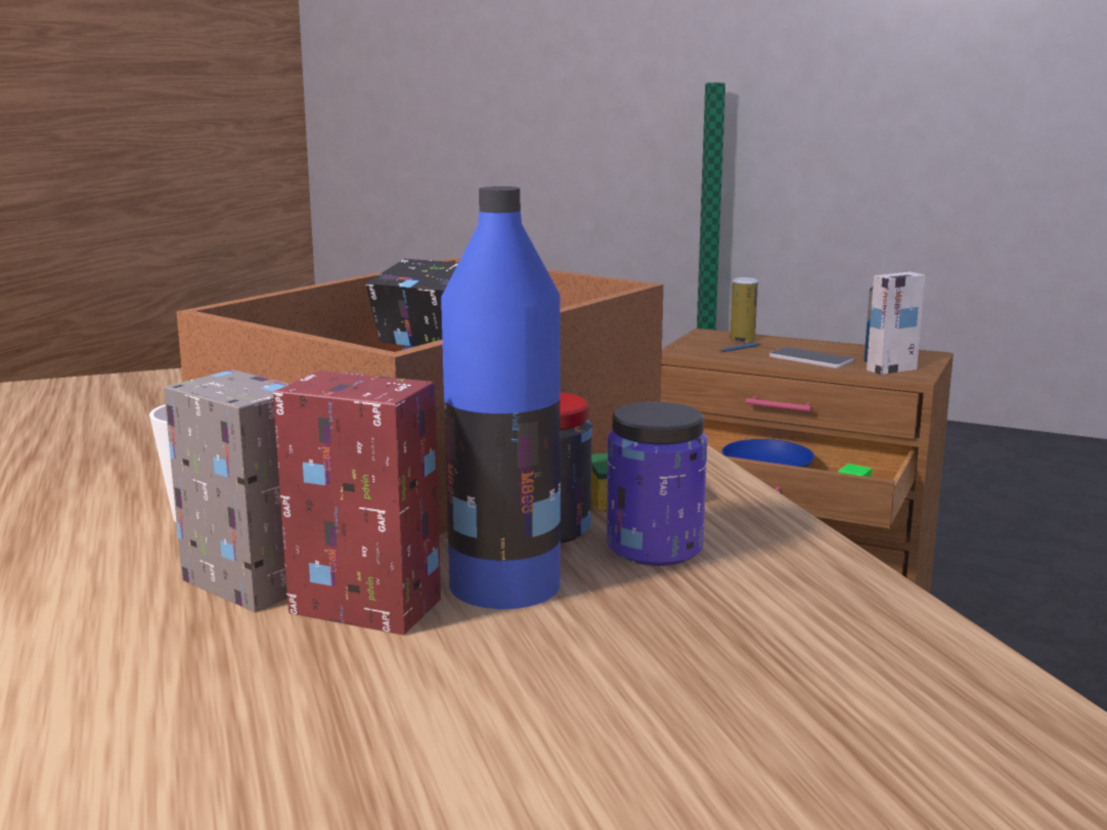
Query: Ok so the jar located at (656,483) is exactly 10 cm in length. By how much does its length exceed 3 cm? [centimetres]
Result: 7 cm
